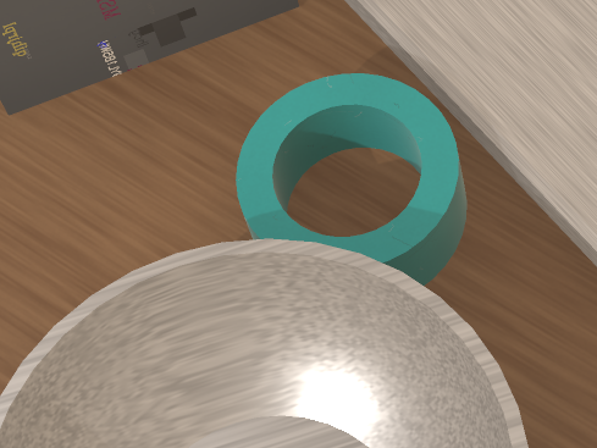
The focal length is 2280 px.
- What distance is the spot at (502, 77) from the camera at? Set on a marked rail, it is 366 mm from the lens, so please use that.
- 366 mm
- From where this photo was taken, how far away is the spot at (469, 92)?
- roughly 366 mm
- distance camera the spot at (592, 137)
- roughly 358 mm
